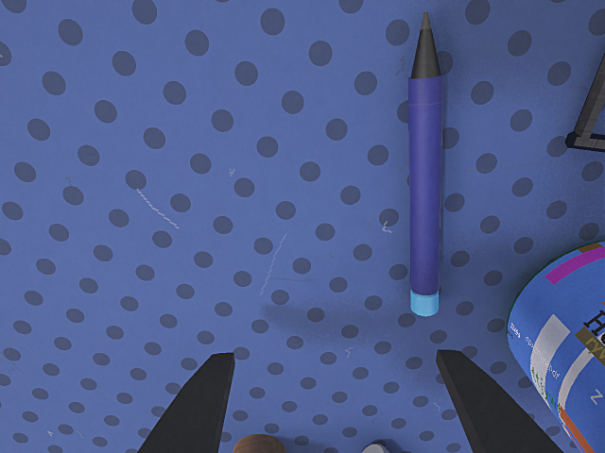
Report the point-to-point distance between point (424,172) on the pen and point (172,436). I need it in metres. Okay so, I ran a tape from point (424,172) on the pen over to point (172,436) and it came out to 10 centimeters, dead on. 0.1 m
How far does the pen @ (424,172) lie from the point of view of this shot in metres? Around 0.12 m
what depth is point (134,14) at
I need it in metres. Around 0.111 m
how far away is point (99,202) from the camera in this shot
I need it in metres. Around 0.134 m
